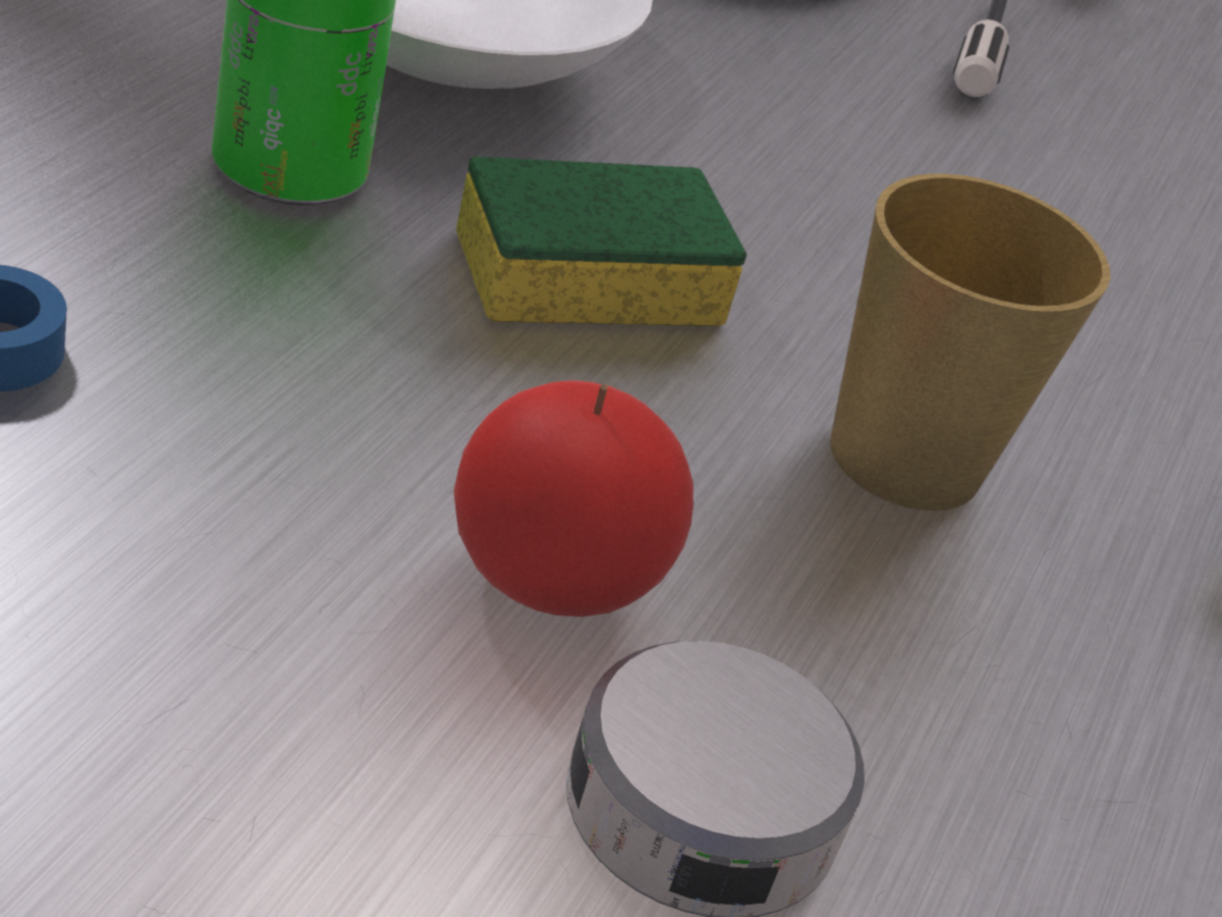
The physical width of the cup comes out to 2.9 in.
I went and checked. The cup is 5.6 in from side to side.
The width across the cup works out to 5.6 in.
